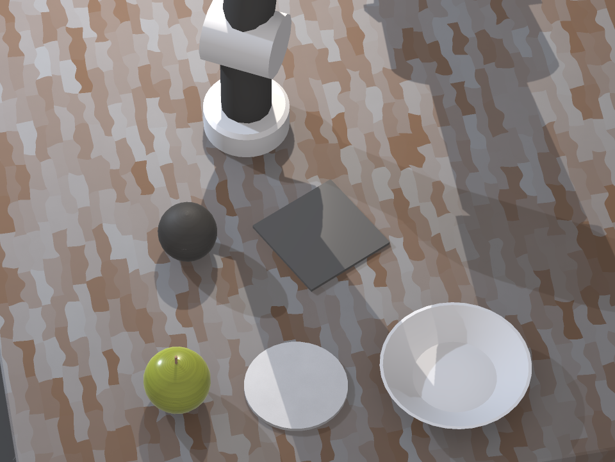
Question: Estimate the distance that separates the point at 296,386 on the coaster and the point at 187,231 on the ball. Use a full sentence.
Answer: The segment joining the point at 296,386 on the coaster and the point at 187,231 on the ball has a length of 0.6 ft.

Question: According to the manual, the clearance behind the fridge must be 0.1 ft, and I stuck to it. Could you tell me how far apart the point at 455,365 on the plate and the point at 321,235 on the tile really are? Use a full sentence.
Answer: The distance from the point at 455,365 on the plate to the point at 321,235 on the tile is 0.6 ft.

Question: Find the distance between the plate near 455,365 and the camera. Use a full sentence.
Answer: The distance from the camera to the plate near 455,365 is 9 ft.

